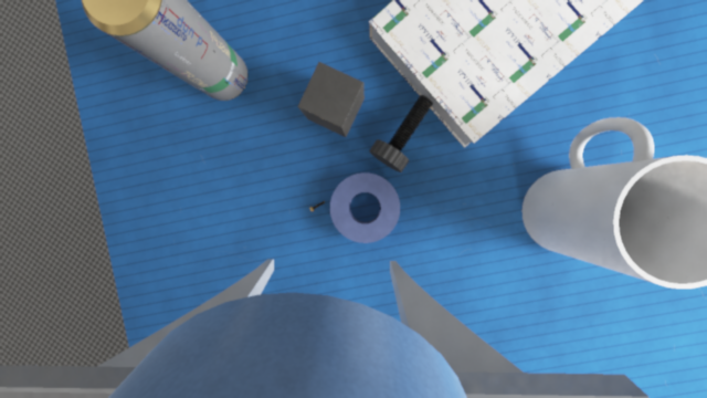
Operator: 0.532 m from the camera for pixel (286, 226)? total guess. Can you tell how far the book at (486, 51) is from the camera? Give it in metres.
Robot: 0.266
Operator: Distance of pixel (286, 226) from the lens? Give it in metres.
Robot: 0.307
